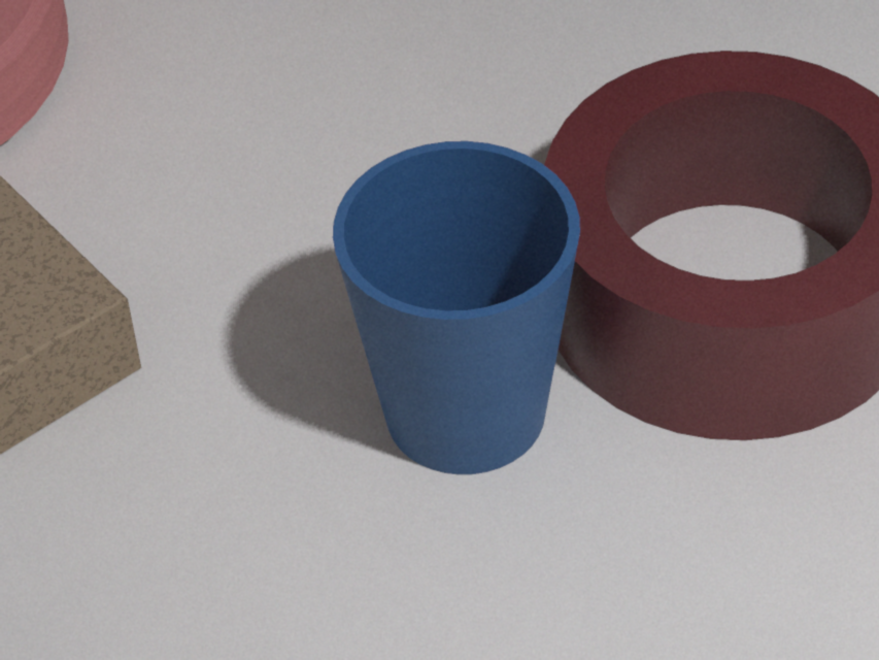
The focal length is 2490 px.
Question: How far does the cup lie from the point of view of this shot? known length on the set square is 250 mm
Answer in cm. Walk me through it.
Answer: Physical span ≈ 9.2 cm
Opposite edges: (430, 143), (522, 453)
Apparent span = √((522 − 430)² + (453 − 143)²) = 323 px
Depth = focal length × physical span / apparent span = 2490 × 9.2 / 323 = 70.9 cm
